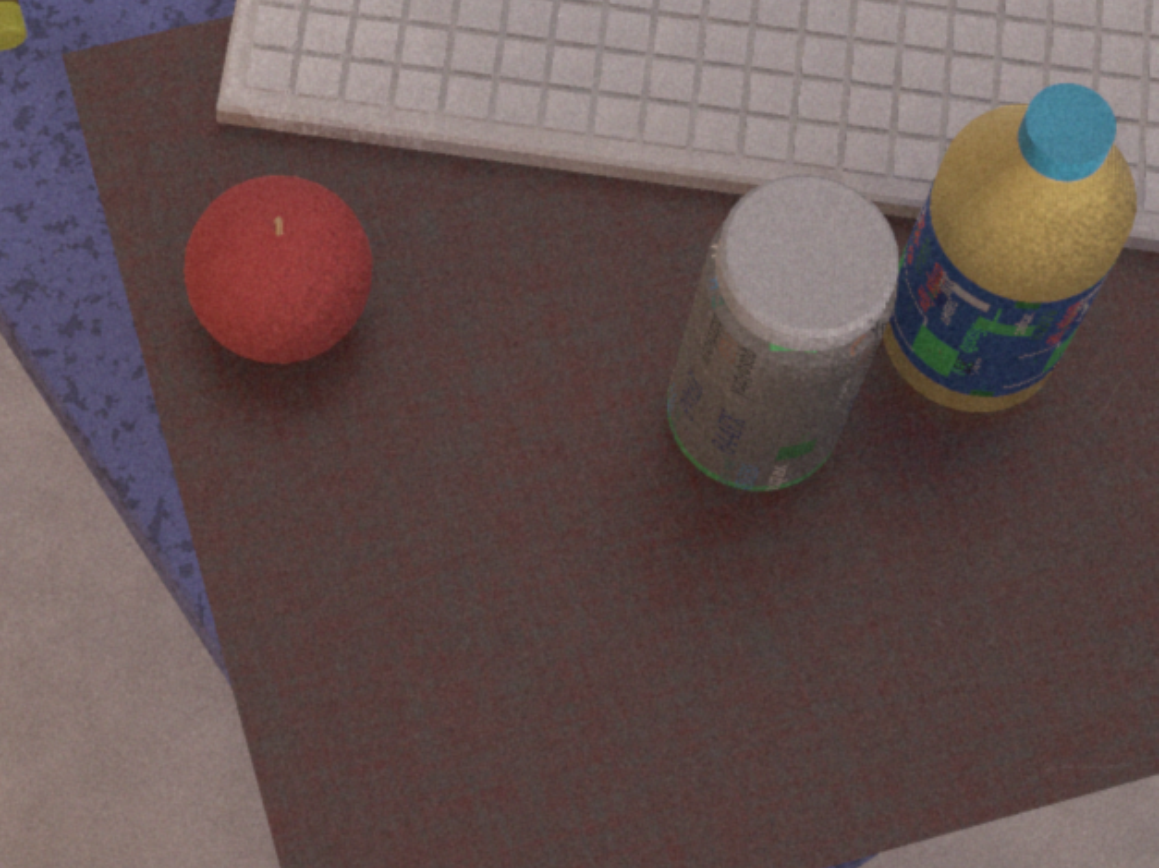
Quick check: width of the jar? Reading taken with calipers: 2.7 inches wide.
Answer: 2.7 inches
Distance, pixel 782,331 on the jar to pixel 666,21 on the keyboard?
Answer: 9.4 inches
